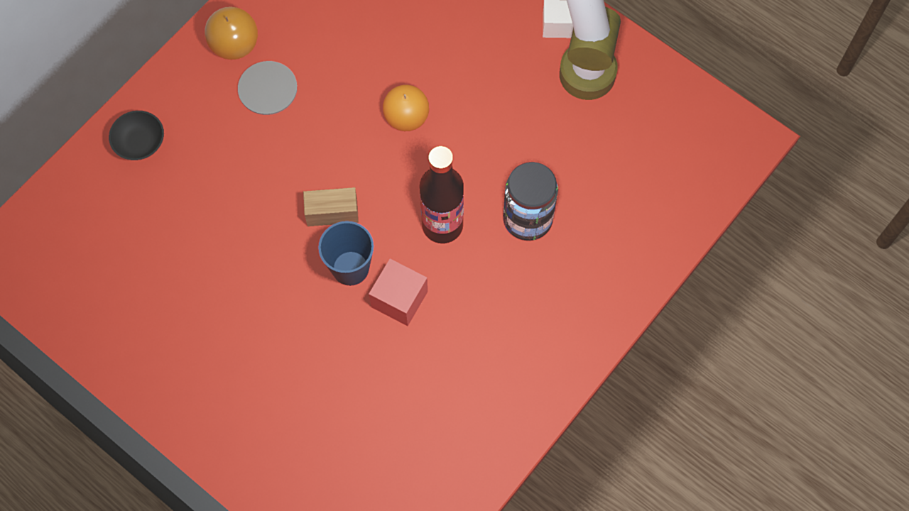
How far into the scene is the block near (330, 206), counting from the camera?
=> About 195 centimeters
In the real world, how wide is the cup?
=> About 8 centimeters
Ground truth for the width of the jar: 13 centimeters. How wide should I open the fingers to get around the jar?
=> 13 centimeters
